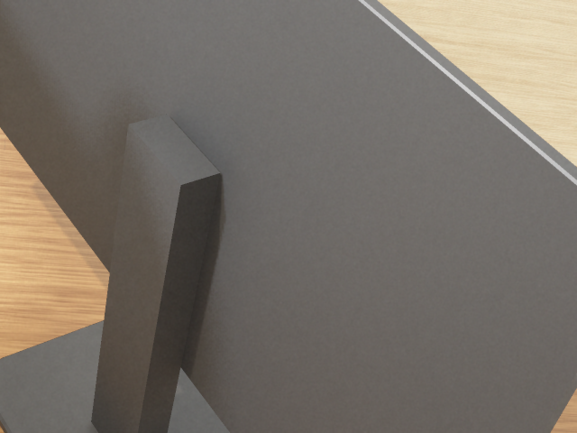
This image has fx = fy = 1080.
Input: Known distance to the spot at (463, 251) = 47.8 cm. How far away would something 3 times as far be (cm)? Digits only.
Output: 143.4
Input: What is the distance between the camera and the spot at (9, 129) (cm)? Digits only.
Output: 87.8
